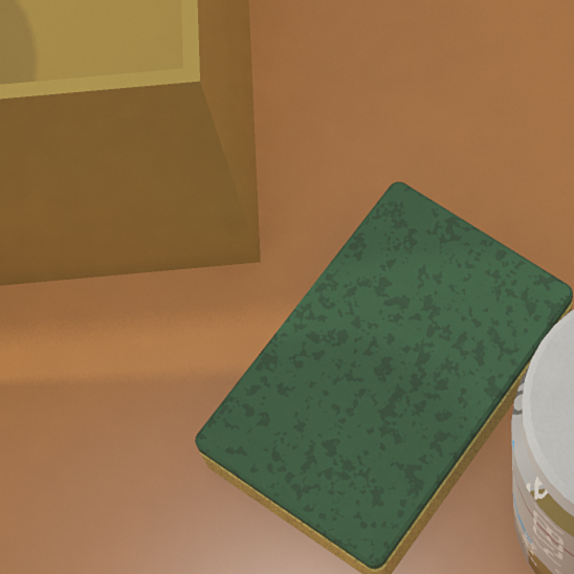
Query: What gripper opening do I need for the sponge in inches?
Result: 2.7 in.
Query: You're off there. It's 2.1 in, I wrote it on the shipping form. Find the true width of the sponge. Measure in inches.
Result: 2.1 in.
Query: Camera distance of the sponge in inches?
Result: 16.5 in.
